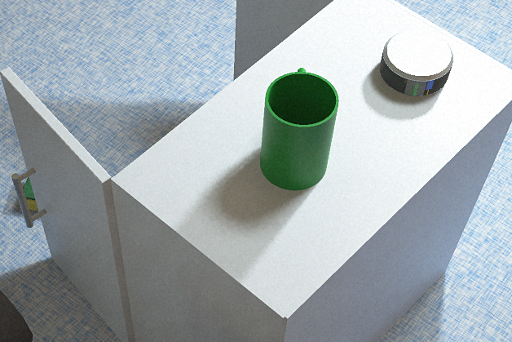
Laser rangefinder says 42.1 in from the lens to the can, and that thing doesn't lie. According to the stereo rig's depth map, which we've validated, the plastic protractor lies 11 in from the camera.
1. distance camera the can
42.1 in.
